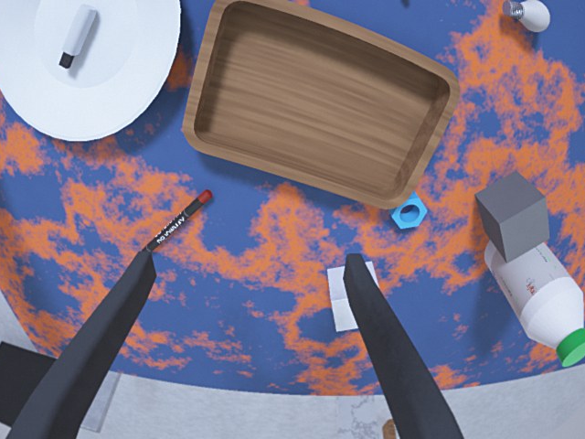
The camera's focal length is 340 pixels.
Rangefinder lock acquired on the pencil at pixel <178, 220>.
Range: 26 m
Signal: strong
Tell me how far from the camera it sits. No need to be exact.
Roughly 26 cm. The 26 m figure must have the wrong number or unit.
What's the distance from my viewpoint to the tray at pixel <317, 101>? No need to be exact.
22 cm.
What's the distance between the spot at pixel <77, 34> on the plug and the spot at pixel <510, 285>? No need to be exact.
38 cm.
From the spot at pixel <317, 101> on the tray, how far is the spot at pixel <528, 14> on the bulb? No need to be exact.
17 cm.
